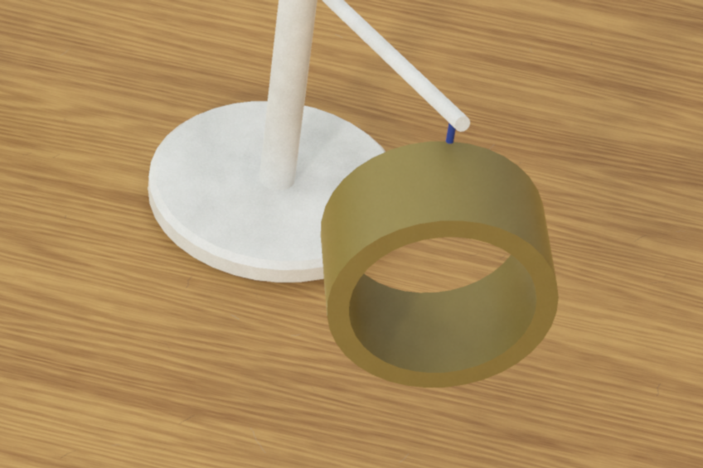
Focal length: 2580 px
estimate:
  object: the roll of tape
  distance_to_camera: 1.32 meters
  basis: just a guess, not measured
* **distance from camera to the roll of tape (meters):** 1.09
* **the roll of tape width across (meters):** 0.09
